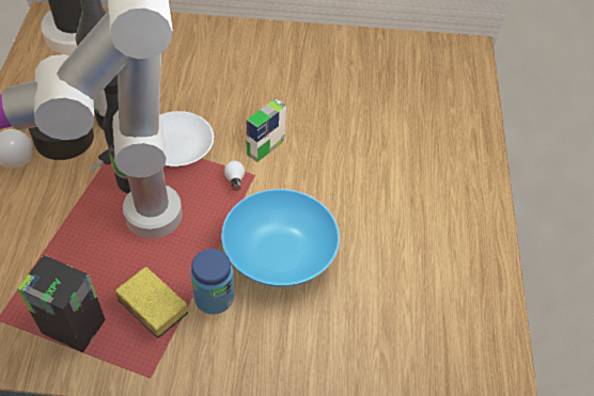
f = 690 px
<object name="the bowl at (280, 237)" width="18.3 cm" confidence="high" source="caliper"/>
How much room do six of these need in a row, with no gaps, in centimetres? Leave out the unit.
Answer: 109.8
